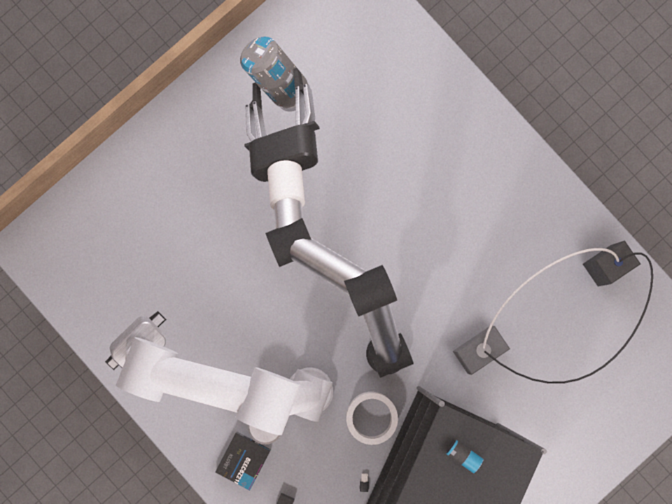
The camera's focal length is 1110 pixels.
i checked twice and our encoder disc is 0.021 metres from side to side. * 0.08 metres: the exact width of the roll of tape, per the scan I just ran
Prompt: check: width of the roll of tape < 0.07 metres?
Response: No.

